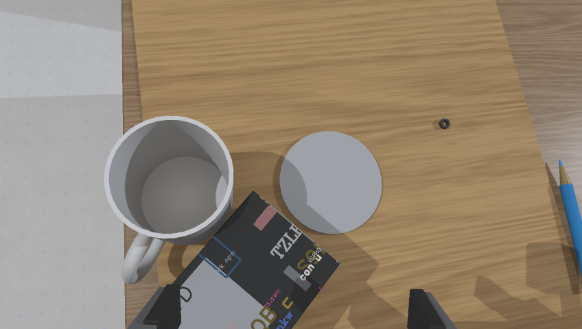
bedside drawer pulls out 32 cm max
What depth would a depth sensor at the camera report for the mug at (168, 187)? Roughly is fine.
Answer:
37 cm
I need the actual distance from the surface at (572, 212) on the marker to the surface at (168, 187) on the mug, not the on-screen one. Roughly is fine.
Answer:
40 cm
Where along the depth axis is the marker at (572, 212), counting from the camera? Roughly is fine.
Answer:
42 cm
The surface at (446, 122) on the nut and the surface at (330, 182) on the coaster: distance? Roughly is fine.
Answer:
14 cm
